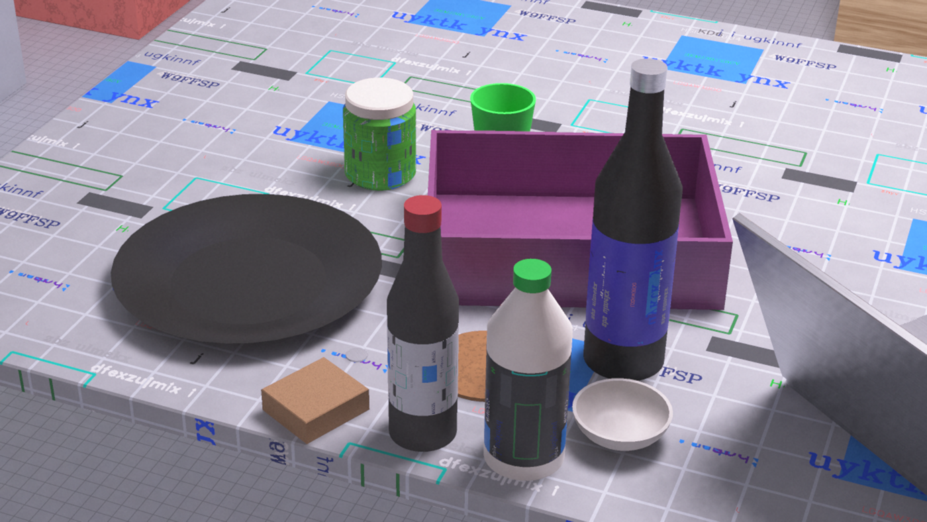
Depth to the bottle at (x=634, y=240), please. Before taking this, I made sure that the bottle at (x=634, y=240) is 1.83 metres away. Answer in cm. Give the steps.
Distance from the camera ≈ 183.0 cm (given)
So the depth is 183.0 cm.
